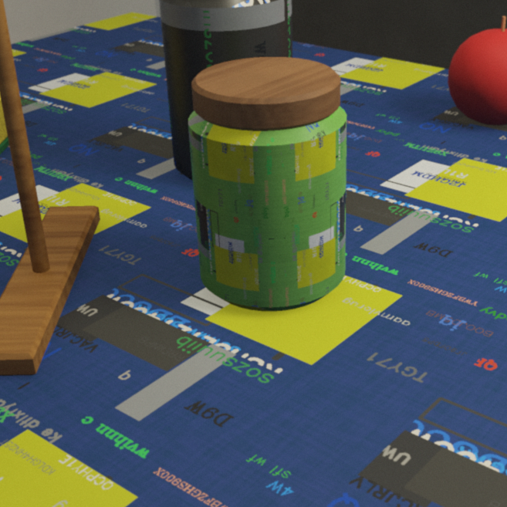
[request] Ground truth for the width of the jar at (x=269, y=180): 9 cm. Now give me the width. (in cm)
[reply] 9 cm
